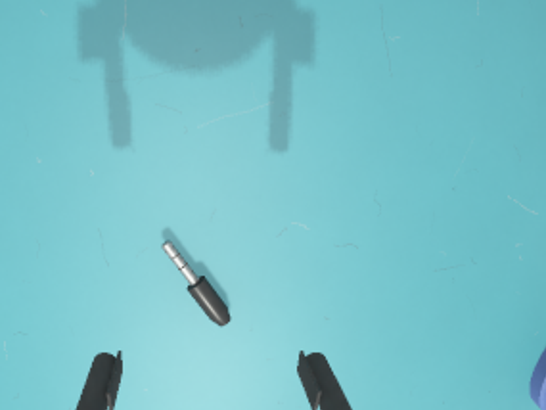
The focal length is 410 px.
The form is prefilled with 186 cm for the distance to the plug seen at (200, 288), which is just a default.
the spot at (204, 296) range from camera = 22.9 cm.
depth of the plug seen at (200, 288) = 22.8 cm.
